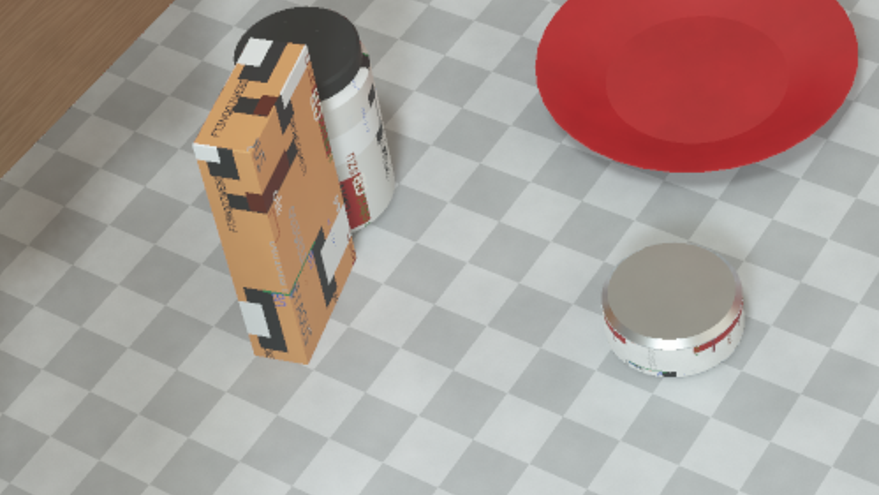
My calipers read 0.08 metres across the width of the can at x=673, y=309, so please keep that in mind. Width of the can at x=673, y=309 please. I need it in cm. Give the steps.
Real size = 8.0 cm, as given
No estimate is needed, so the answer is 8.0 cm.
